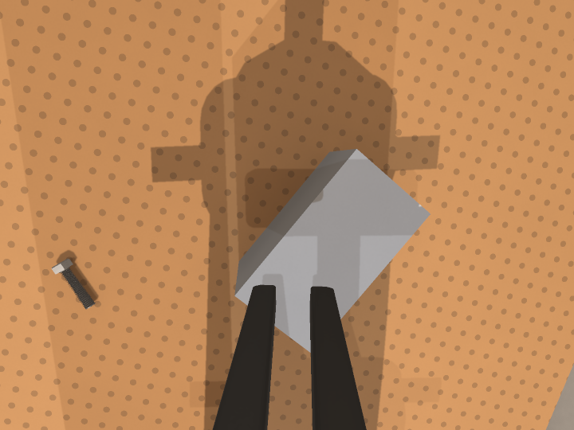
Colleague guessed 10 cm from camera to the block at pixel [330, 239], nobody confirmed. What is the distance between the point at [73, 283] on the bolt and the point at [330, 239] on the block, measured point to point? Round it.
A string stretched from the point at [73, 283] on the bolt to the point at [330, 239] on the block would measure 12 cm.
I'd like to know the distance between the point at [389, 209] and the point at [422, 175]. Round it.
The segment joining the point at [389, 209] and the point at [422, 175] has a length of 6 cm.
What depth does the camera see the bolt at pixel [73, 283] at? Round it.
The camera depth at the bolt at pixel [73, 283] is 17 cm.
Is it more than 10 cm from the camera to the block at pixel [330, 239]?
yes
